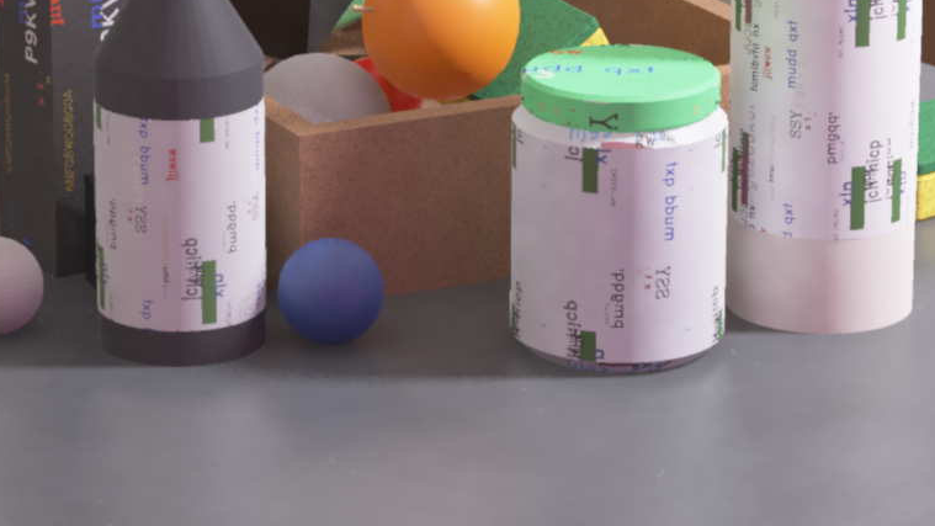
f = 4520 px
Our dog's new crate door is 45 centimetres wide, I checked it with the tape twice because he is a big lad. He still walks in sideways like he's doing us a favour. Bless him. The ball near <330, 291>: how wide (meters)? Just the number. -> 0.04
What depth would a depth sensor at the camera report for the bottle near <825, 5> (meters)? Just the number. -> 1.79
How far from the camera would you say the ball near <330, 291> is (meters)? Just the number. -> 1.8
